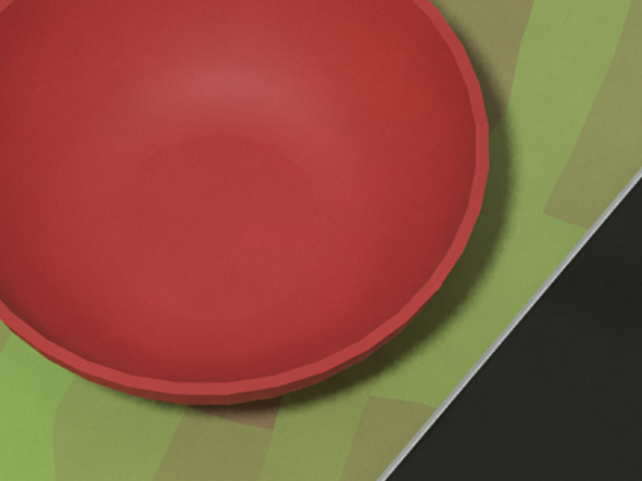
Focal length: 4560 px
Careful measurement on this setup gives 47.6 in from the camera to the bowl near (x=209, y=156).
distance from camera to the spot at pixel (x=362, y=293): 46.5 in
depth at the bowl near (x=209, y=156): 47.6 in
